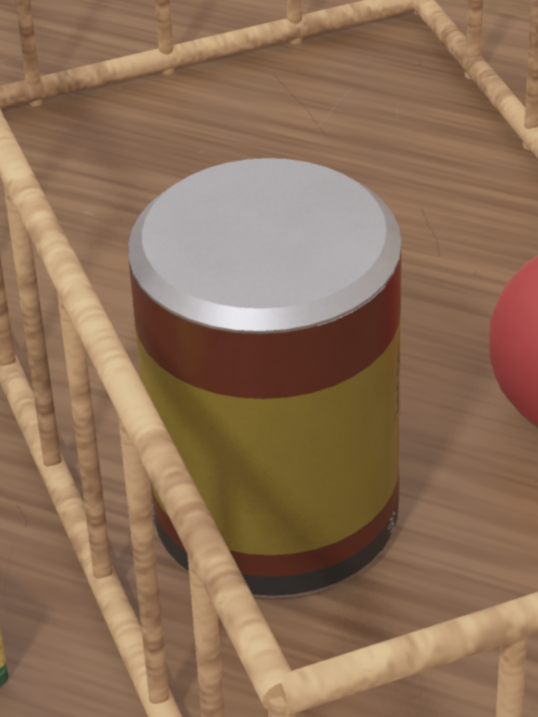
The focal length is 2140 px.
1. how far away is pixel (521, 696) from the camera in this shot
46.9 centimeters
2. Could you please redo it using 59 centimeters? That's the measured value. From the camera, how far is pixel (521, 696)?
59 centimeters
